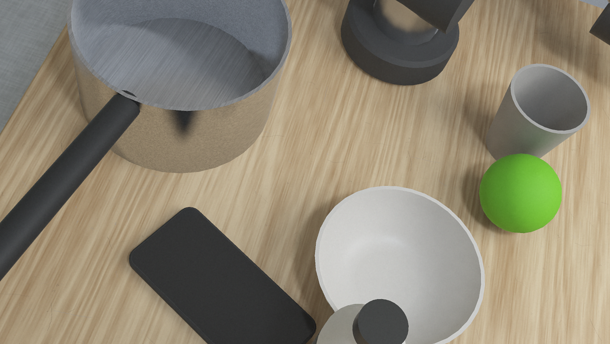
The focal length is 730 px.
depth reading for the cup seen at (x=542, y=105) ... 26.1 inches
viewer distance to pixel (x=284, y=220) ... 23.6 inches
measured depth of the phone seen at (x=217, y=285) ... 21.8 inches
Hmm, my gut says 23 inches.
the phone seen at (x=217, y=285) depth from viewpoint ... 21.8 inches
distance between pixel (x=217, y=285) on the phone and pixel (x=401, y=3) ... 11.3 inches
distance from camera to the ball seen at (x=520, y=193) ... 23 inches
